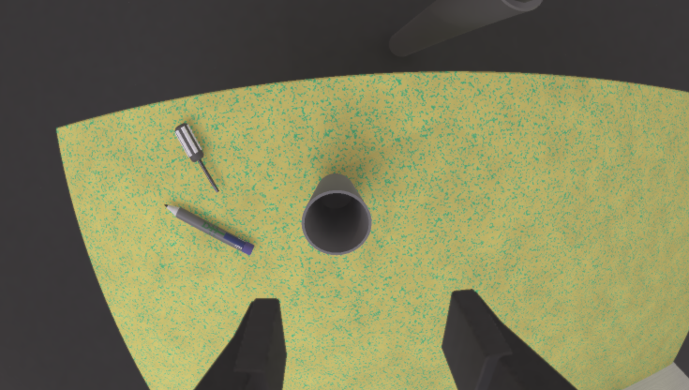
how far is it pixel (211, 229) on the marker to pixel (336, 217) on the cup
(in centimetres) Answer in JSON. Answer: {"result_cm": 17.6}
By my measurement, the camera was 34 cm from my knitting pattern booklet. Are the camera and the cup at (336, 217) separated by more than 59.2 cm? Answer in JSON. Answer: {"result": false}
